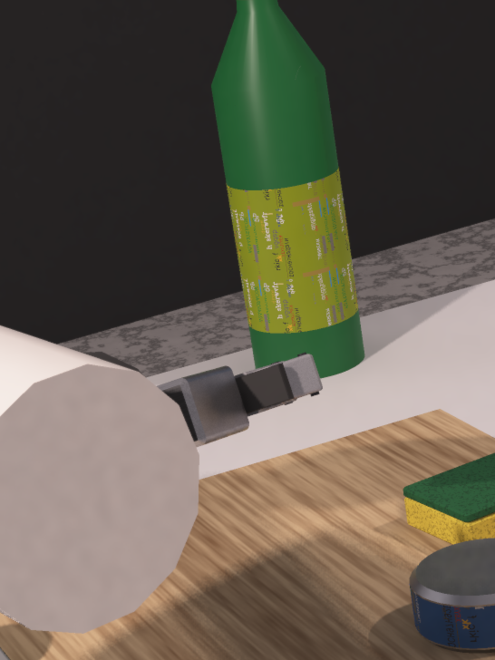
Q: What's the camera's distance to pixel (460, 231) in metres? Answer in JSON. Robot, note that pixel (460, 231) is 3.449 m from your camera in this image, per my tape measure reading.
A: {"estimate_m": 3.449}
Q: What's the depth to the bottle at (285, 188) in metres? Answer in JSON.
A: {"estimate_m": 1.25}
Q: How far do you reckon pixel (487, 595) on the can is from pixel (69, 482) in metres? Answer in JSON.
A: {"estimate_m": 0.303}
